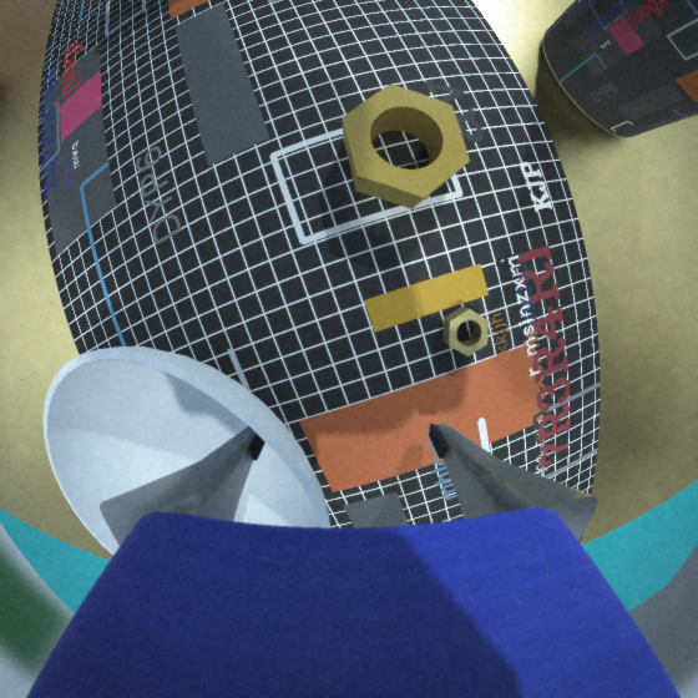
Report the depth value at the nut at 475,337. 11.7 centimeters
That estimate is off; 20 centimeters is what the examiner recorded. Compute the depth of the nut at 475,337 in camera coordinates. 20 centimeters
